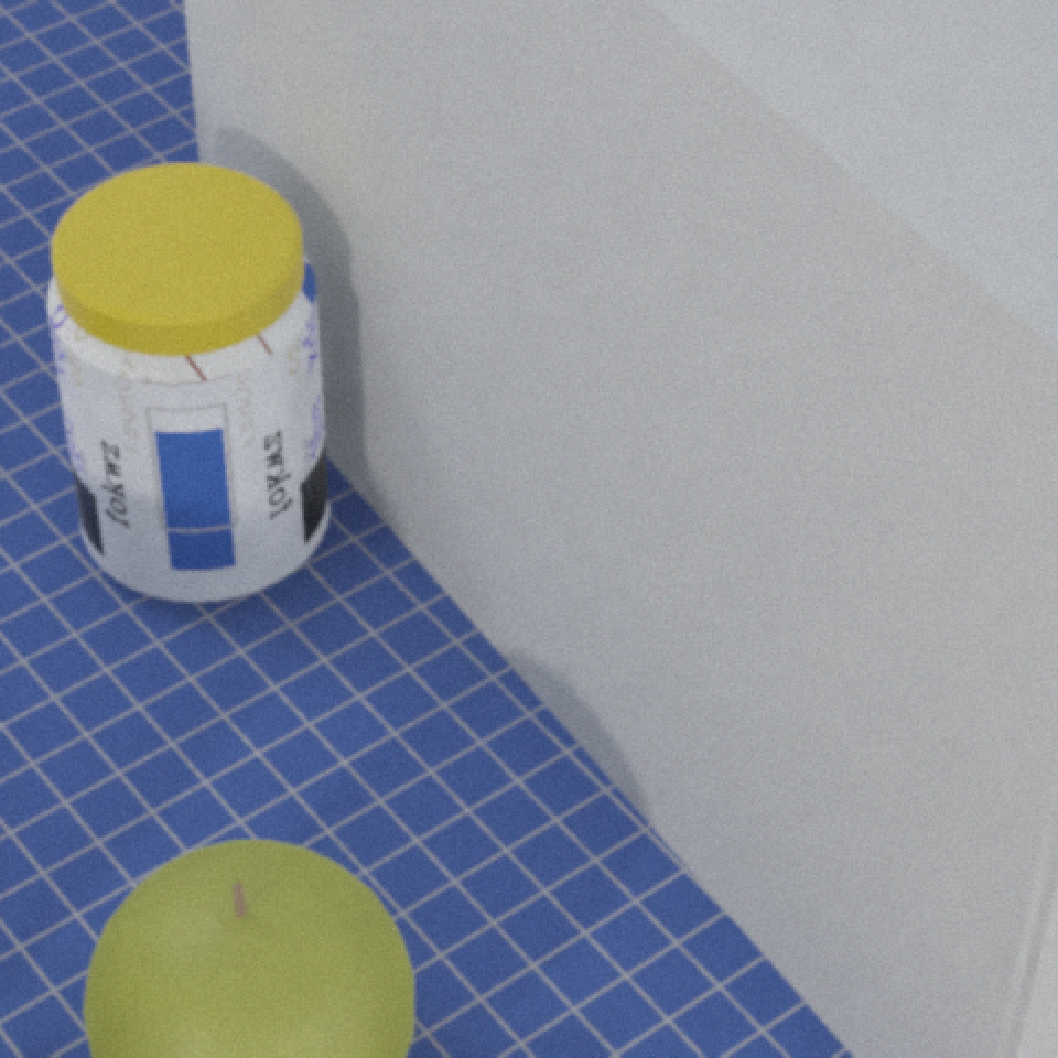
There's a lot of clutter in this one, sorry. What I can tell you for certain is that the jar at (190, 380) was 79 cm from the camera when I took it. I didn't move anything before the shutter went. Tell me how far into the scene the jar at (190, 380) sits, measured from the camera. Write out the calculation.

Depth = 79.0 cm (as stated)
There's nothing to calculate: the depth is 79.0 cm.
